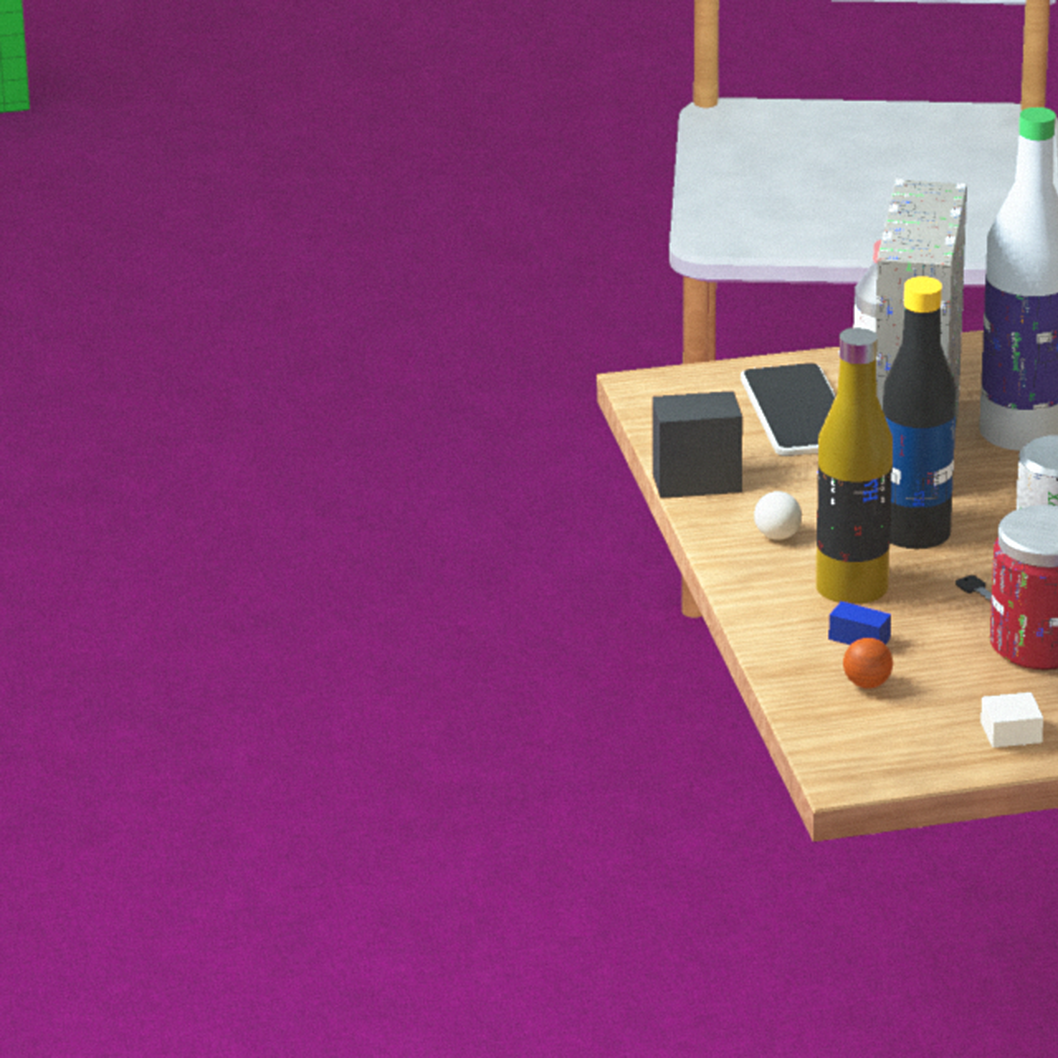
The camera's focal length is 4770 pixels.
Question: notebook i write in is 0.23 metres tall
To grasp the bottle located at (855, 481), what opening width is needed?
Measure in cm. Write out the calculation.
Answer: Depth ≈ 383.5 cm
Edges: (819, 465), (892, 467)
Apparent span = √((892 - 819)² + (467 - 465)²) = 73 px
Physical span = depth × apparent span / focal length = 383.5 × 73 / 4770 = 5.9 cm
